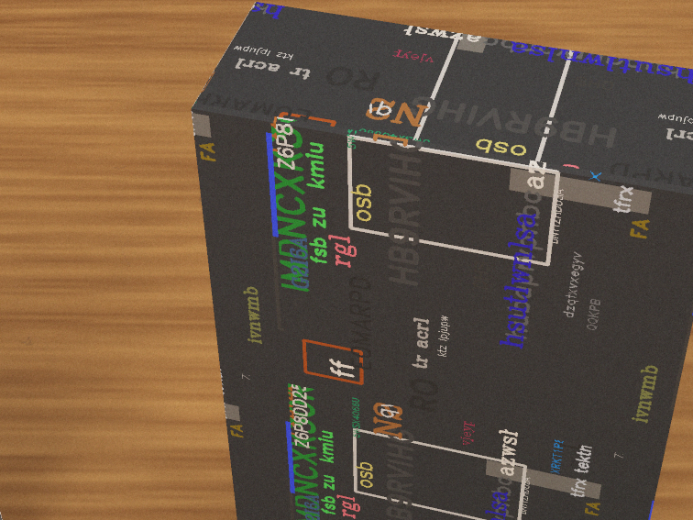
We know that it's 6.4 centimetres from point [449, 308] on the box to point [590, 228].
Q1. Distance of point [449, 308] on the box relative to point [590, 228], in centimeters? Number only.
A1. 6.4

